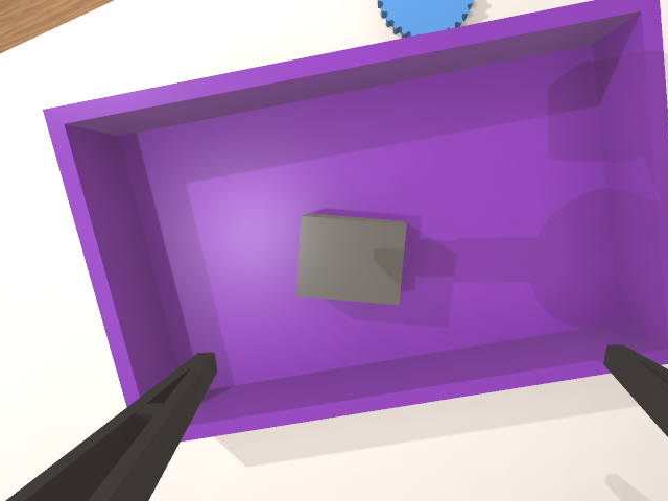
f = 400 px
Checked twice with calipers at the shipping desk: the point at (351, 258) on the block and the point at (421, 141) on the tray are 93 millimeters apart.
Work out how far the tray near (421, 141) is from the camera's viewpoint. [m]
0.264 m.
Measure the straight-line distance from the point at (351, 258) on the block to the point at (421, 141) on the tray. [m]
0.093 m.
